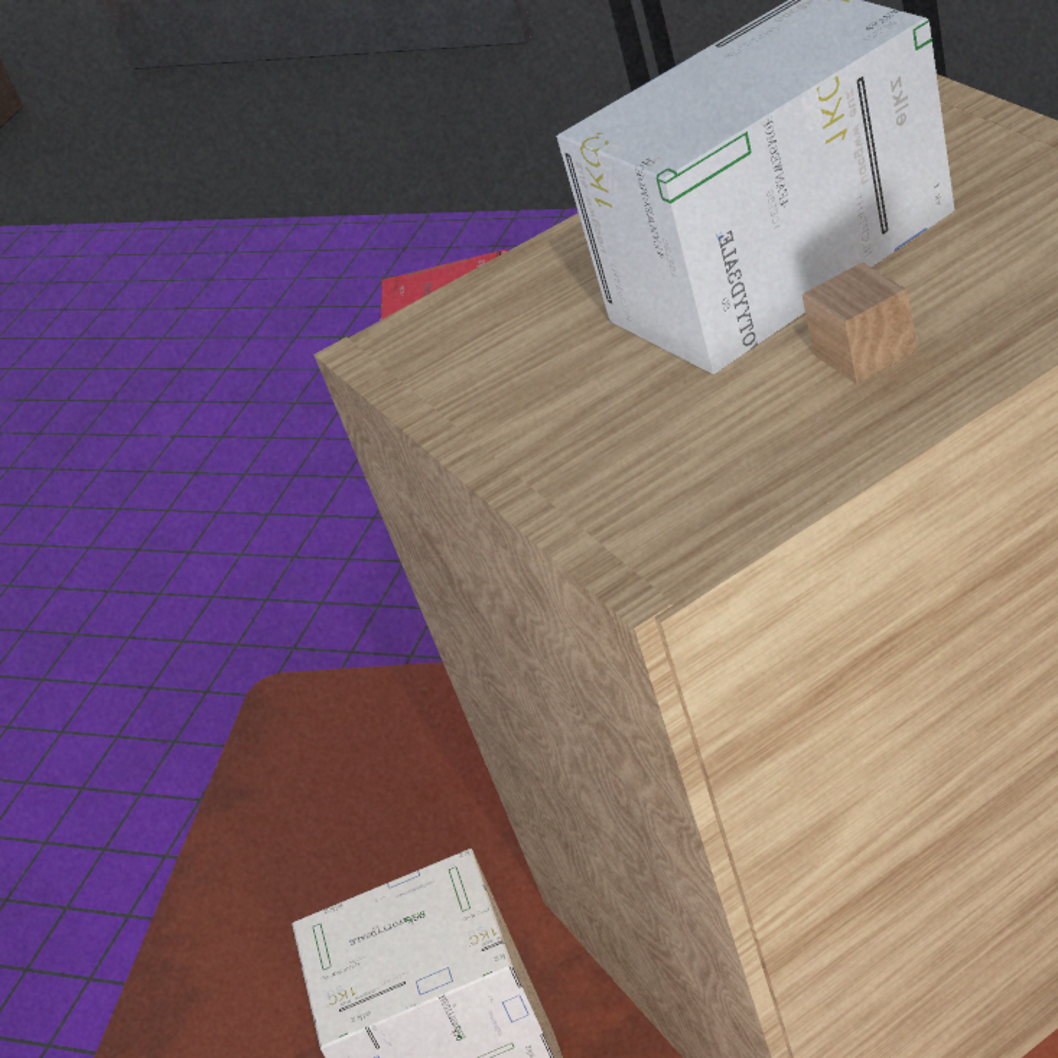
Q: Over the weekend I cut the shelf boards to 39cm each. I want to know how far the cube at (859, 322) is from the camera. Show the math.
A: Actual size ≈ 3.7 cm
Edge pixels: (813, 348), (908, 296)
Apparent size = √((908 - 813)² + (348 - 296)²) = 108 px
Focal length ≈ 1820 px
Distance = focal length × actual size / apparent size = 1820 × 3.7 / 108 = 62.4 cm
